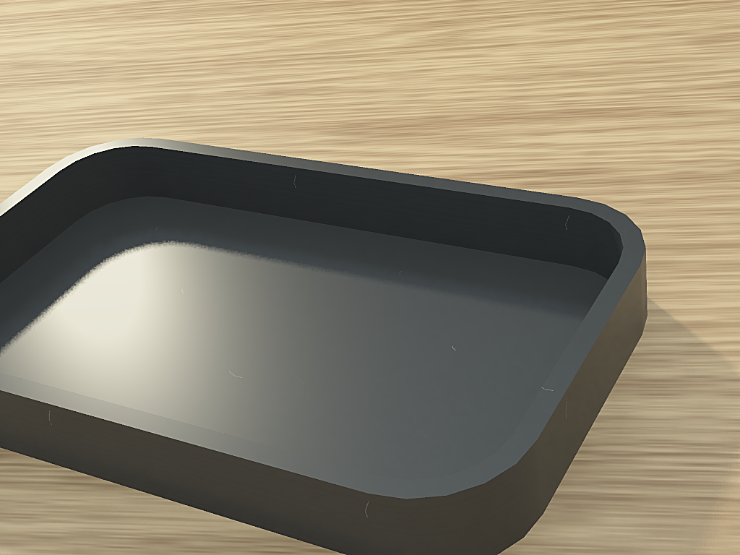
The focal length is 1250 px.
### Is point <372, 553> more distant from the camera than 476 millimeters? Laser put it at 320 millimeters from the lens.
no

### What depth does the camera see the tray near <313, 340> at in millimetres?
roughly 401 millimeters

